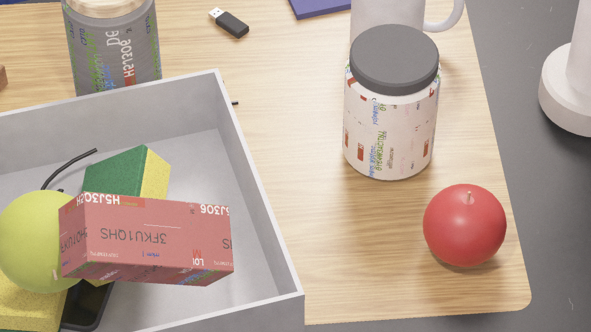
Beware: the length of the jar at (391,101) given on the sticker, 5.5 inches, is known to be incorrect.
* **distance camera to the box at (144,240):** 43.4 inches.
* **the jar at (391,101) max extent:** 5.4 inches.
